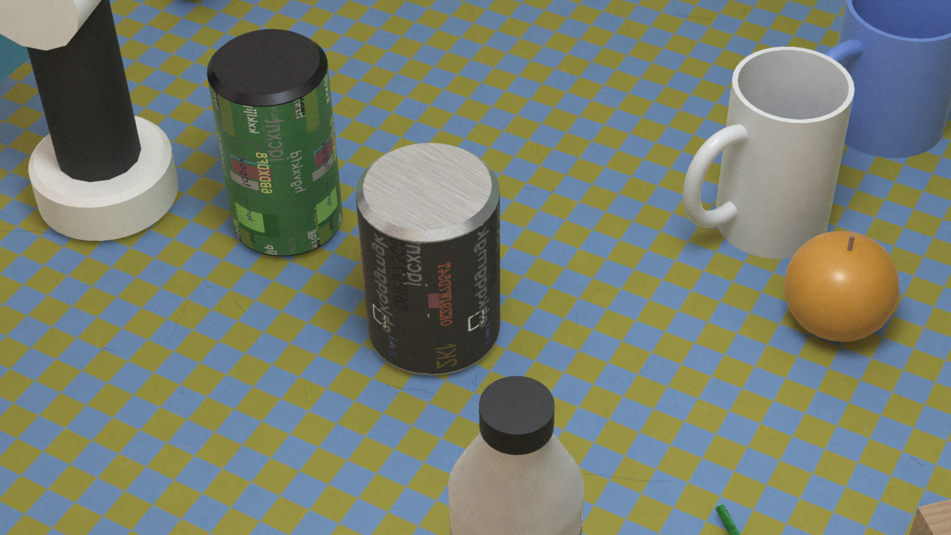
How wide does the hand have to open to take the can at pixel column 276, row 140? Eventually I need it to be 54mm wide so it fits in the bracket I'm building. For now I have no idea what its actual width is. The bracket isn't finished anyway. Something like 64mm.
